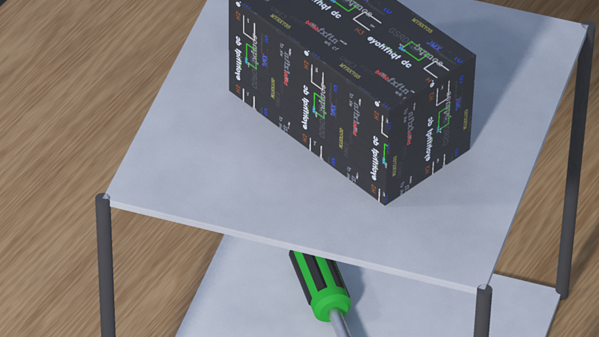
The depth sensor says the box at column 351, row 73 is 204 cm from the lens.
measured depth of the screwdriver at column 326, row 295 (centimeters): 234
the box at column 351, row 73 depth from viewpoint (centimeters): 204
